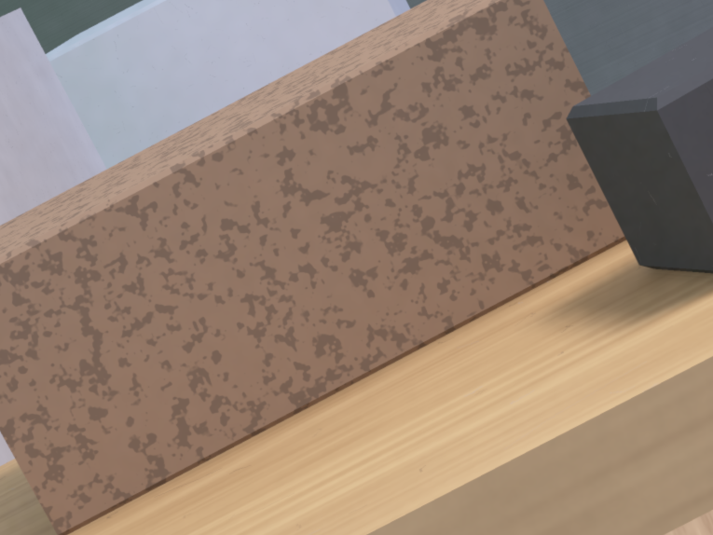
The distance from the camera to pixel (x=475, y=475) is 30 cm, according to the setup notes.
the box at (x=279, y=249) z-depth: 38.3 cm
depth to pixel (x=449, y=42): 38.1 cm
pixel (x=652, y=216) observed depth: 34.5 cm
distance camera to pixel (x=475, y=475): 30 cm
